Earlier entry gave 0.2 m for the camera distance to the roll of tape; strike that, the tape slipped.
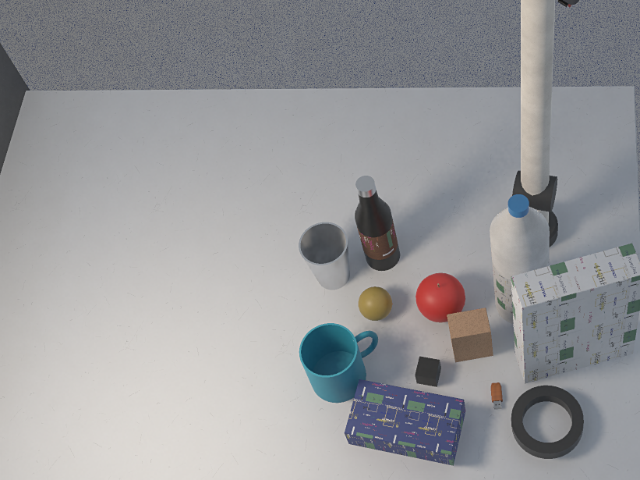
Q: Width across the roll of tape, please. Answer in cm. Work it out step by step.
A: Depth ≈ 174.2 cm
Endpoints: (511, 422), (583, 422)
Size in the image = 583 − 511 = 72 px
Focal length ≈ 1140 px
True size = depth × size in the image ÷ focal length = 174.2 × 72 ÷ 1140 = 11.0 cm
